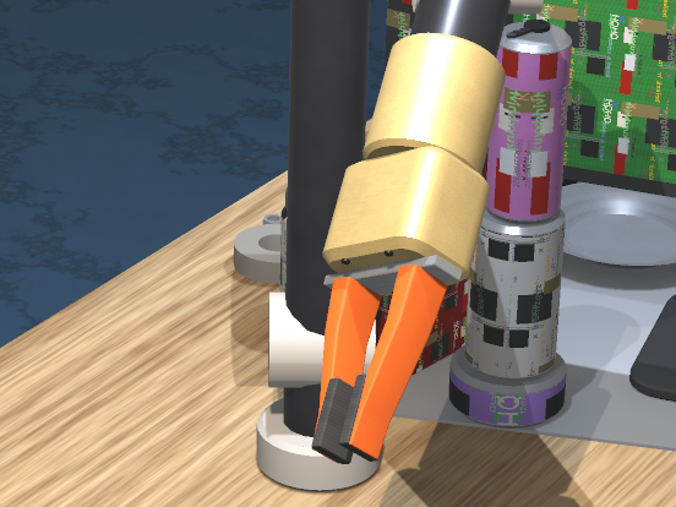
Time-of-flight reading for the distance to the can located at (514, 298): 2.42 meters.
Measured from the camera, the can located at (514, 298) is 2.42 meters away.
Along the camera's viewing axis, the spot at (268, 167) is 5.04 meters out.
